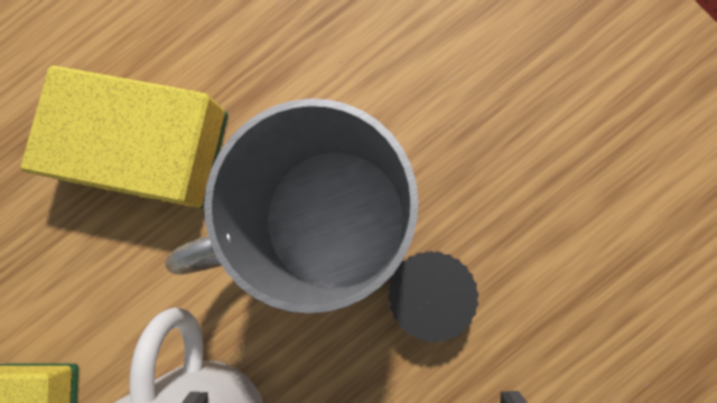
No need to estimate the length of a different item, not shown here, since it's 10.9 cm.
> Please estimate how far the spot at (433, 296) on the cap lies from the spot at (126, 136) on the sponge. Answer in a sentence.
The Euclidean distance from the spot at (433, 296) on the cap to the spot at (126, 136) on the sponge measures 19.5 cm.
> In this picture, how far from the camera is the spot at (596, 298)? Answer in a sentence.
The distance from the camera to the spot at (596, 298) is 26.5 cm.
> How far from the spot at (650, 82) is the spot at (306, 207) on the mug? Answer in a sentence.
Measured in 3D, the distance from the spot at (306, 207) on the mug to the spot at (650, 82) is 22.4 cm.
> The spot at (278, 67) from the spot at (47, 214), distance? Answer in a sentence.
From the spot at (278, 67) to the spot at (47, 214) it is 17.6 cm.
